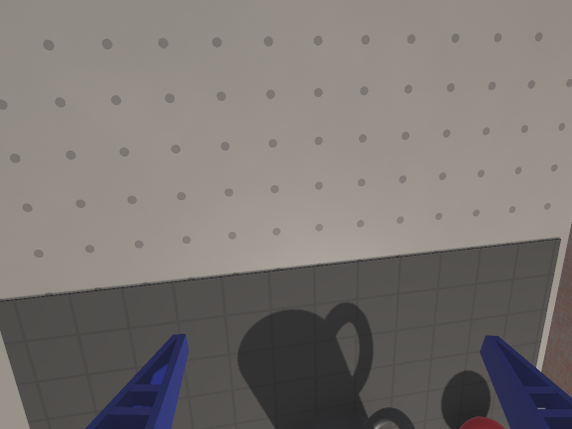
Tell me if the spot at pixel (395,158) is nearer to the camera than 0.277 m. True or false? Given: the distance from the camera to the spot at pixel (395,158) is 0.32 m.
False
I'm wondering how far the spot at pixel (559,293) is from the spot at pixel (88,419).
0.95 m
